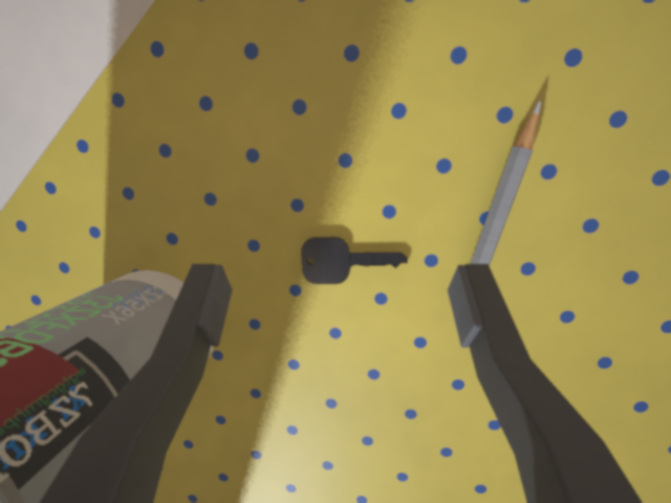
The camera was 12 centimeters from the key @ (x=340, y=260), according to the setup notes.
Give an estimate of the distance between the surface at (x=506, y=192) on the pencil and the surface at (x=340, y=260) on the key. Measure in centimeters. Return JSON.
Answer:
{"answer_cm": 5.7}
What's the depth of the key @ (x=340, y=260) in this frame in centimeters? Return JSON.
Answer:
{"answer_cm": 12}
